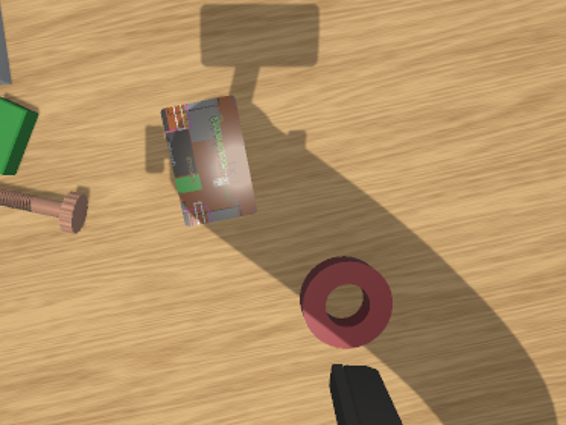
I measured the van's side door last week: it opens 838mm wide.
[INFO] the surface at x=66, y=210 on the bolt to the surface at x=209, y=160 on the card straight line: 103mm
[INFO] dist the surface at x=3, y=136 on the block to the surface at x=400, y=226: 285mm
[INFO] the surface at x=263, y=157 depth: 315mm
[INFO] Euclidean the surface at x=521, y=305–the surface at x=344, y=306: 136mm
